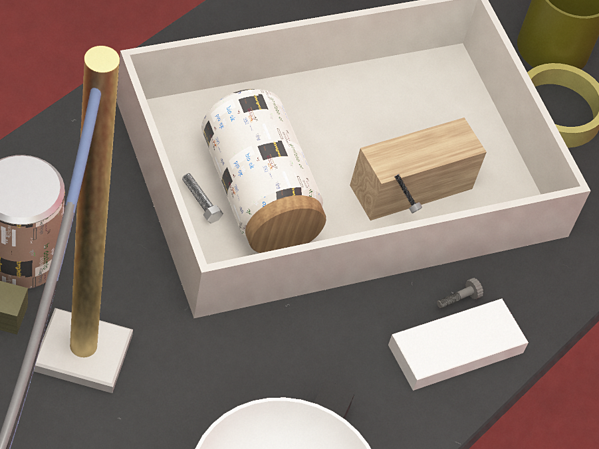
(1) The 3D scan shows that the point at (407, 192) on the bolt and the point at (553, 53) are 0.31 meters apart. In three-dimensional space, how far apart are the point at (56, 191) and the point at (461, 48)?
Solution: 0.58 meters.
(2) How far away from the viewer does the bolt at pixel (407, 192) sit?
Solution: 1.68 meters.
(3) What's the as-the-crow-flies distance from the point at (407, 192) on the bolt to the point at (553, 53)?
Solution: 0.31 meters.
